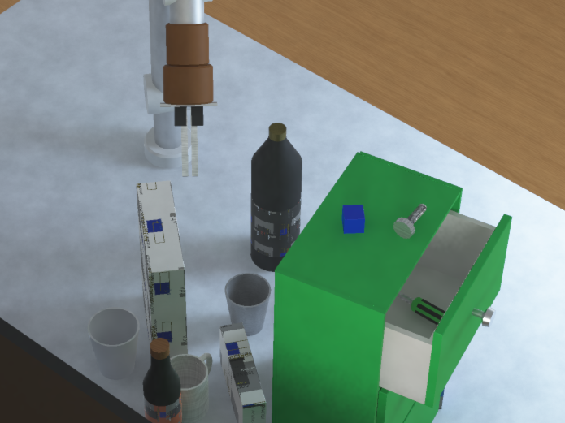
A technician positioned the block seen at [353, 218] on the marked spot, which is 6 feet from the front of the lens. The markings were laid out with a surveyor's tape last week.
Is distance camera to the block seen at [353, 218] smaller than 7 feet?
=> Yes
